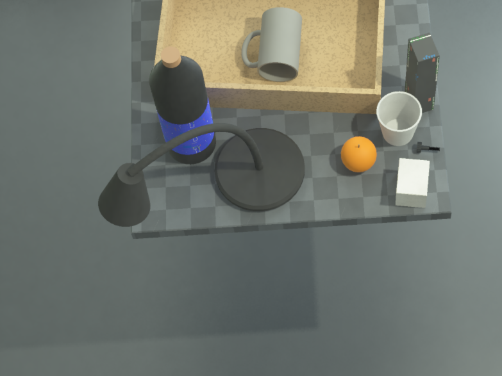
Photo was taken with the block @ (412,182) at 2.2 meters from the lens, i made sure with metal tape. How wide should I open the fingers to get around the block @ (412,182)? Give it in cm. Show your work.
Depth = 220.0 cm (from the question)
Opposite edges: (397, 181), (427, 184)
Size in the image = sqrt((427 - 397)^2 + (184 - 181)^2) = 30 px
Focal length ≈ 1370 px
Physical size = depth * size in the image / focal length = 220.0 * 30 / 1370 = 4.8 cm
